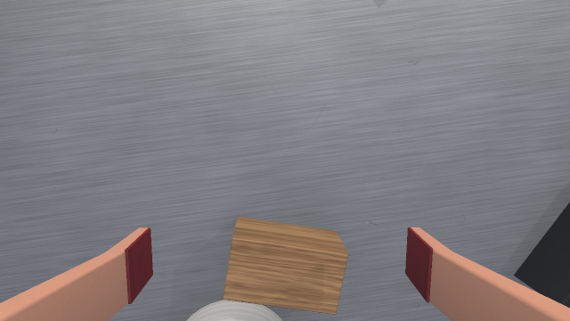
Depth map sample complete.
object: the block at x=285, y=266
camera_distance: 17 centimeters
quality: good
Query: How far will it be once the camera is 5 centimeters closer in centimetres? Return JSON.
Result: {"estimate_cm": 12}
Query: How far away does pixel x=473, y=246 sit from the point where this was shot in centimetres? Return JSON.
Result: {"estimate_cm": 20.8}
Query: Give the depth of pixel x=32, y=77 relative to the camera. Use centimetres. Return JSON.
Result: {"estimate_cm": 18.3}
